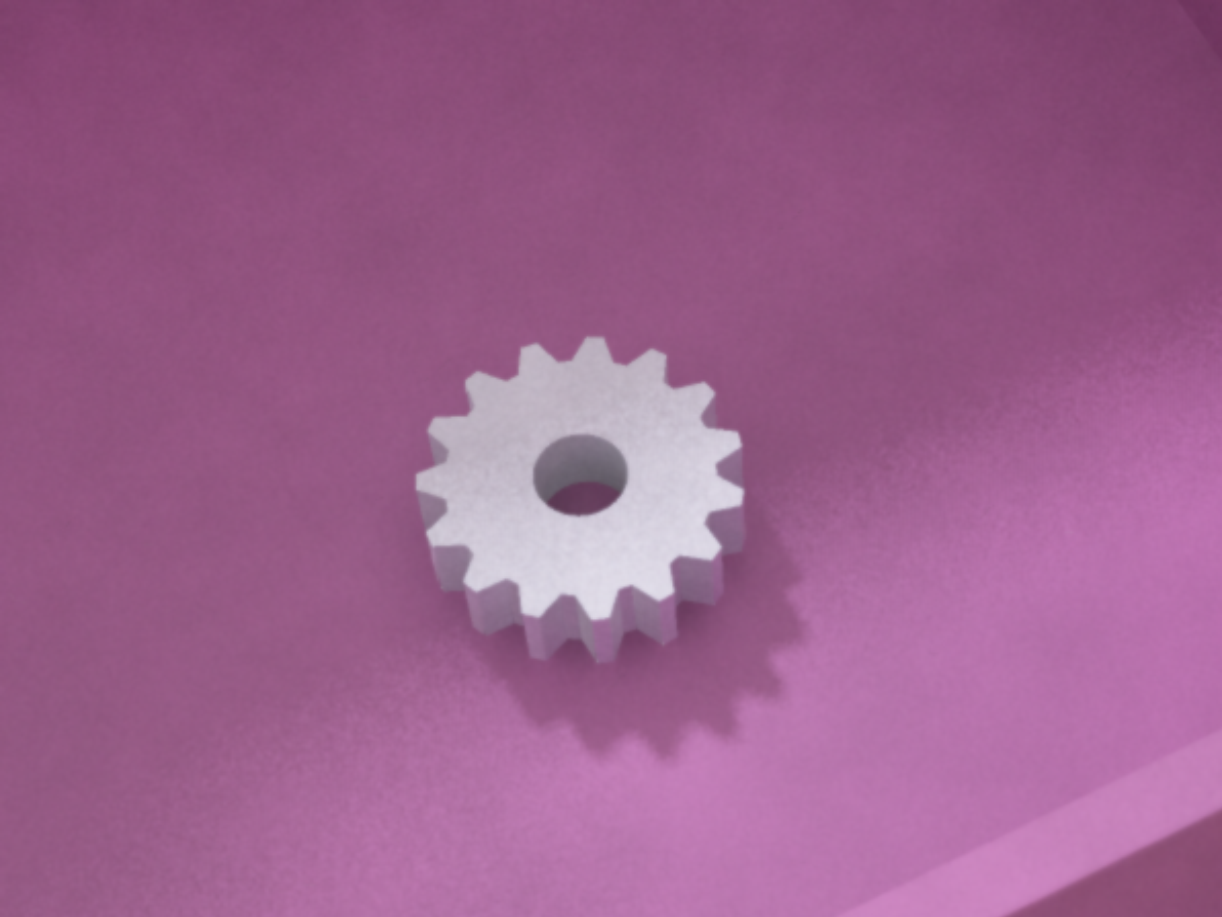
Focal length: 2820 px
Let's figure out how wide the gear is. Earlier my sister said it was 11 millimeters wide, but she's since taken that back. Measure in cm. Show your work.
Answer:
Distance ≈ 40.1 cm
Edge pixels: (419, 499), (743, 499)
Apparent span = 743 − 419 = 324 px
Real span = distance × apparent span ÷ focal length = 40.1 × 324 ÷ 2820 = 4.6 cm
